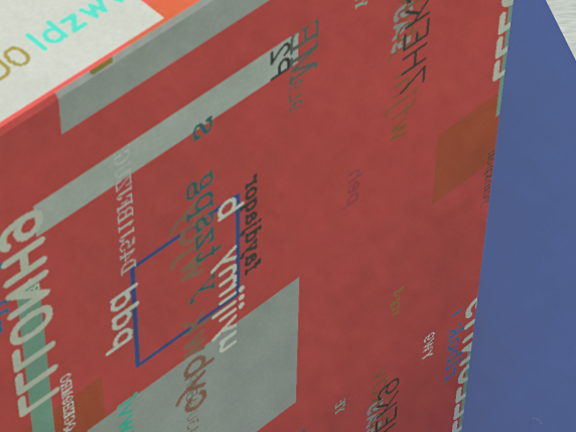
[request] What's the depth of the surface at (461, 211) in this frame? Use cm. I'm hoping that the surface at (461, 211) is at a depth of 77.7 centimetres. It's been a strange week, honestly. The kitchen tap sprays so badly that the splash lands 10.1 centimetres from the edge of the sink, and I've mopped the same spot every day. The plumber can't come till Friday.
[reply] 47.4
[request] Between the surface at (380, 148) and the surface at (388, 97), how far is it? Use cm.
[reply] 1.3
